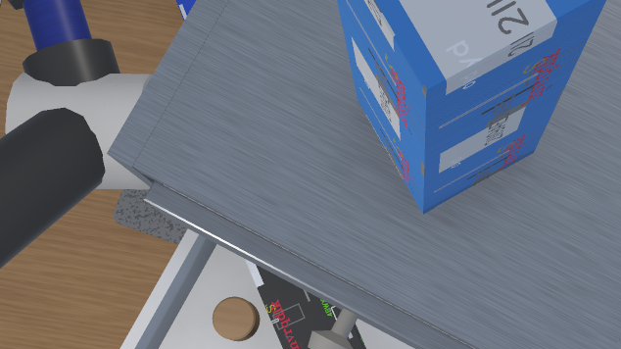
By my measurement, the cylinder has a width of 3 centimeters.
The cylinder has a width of 3 centimeters.
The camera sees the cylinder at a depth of 66.7 centimeters.
